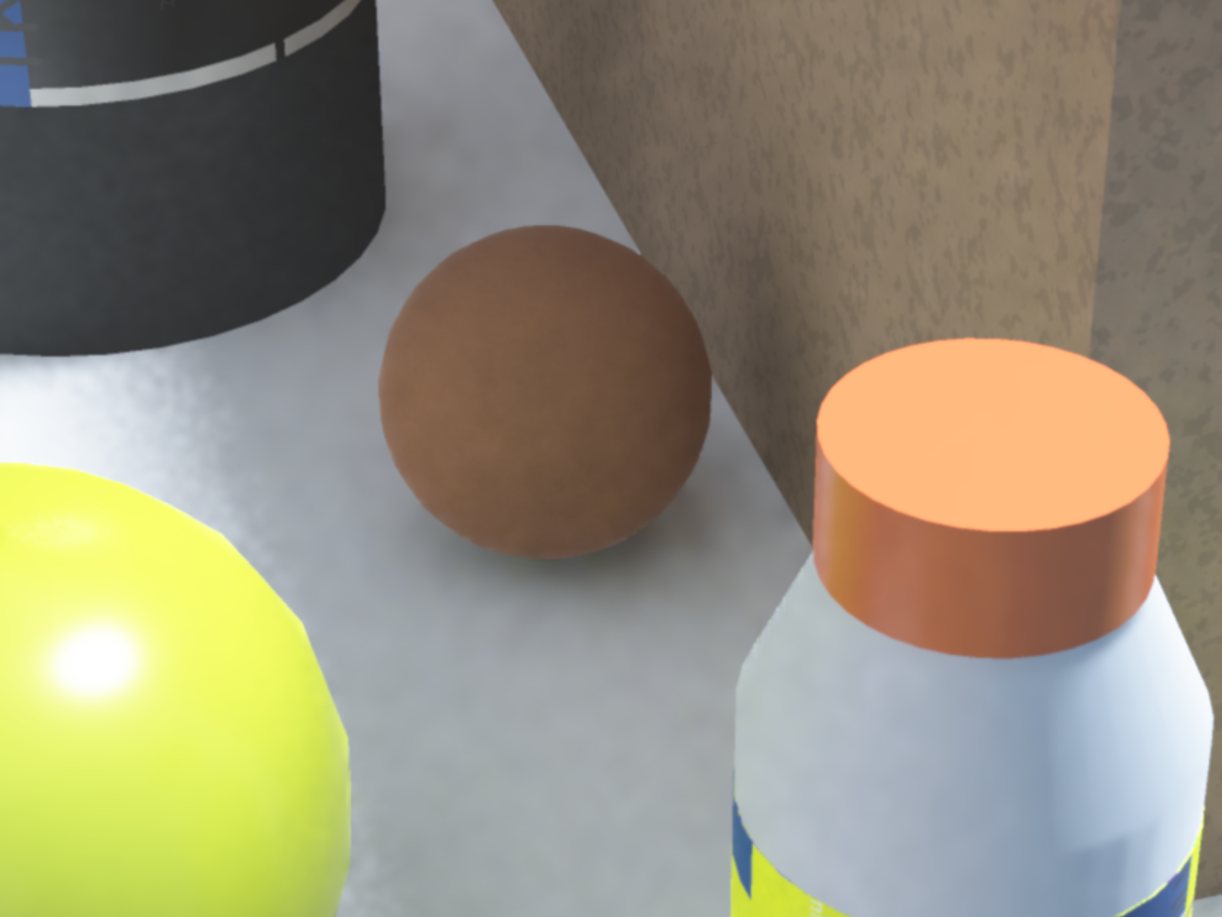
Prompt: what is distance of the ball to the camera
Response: 399 millimetres

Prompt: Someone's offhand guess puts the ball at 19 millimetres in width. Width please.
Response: 42 millimetres

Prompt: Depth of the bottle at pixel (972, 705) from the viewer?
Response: 275 millimetres

